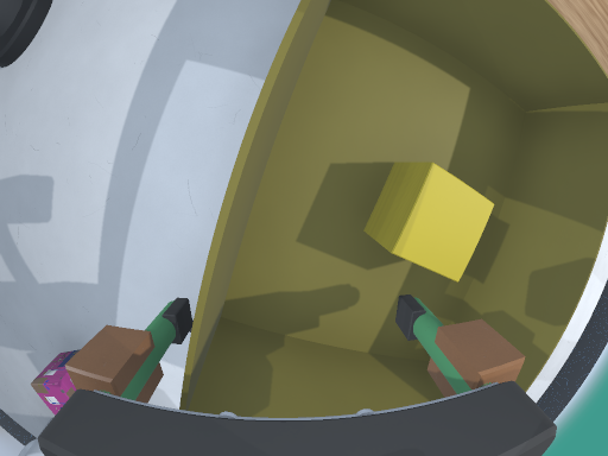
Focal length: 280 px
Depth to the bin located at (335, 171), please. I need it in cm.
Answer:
14.3 centimetres
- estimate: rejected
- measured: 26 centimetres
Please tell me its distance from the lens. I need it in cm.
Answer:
26 centimetres
